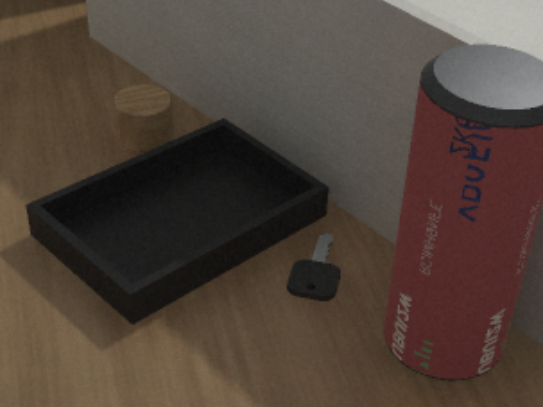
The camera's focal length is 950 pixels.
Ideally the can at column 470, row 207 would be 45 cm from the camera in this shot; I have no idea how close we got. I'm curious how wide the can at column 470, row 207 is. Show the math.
Depth ~ 35.7 cm
Opposite edges: (403, 195), (535, 229)
Apparent span = sqrt((535 - 403)**2 + (229 - 195)**2) = 136 px
Physical span = depth * apparent span / focal length = 35.7 * 136 / 950 = 5.1 cm
